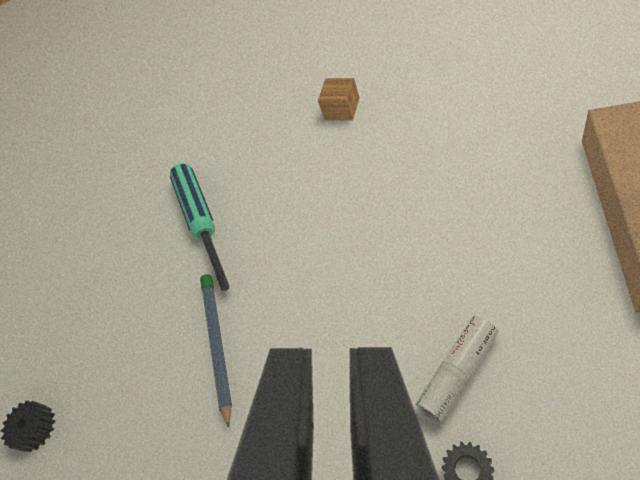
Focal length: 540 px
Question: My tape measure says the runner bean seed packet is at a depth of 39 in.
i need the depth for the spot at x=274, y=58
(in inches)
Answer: 20.8 in

